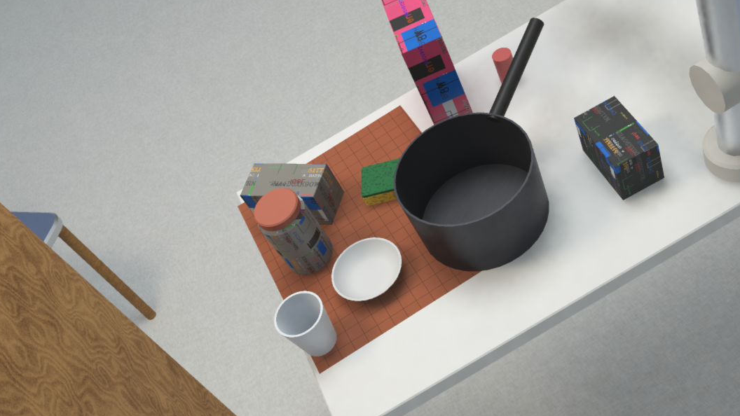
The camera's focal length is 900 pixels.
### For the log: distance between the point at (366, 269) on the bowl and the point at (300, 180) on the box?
Approx. 17.9 cm

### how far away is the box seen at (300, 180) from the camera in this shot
Approx. 139.8 cm

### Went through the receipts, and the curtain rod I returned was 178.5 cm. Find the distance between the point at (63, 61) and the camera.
Approx. 353.9 cm

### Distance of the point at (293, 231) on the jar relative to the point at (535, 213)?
Approx. 34.2 cm

